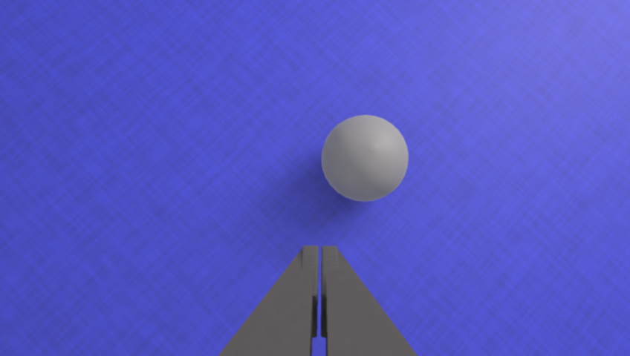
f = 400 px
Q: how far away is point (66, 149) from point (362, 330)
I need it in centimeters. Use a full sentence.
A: Measured in 3D, the distance from point (362, 330) to point (66, 149) is 27 centimeters.
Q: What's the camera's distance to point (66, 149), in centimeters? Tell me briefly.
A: The z-distance from the camera to point (66, 149) is 28 centimeters.
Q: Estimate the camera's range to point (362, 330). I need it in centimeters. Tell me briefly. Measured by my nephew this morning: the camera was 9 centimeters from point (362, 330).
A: Along the camera's viewing axis, point (362, 330) is 9 centimeters out.
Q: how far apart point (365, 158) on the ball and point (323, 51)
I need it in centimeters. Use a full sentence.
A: Taking depth into account, point (365, 158) on the ball and point (323, 51) are 10 centimeters apart.
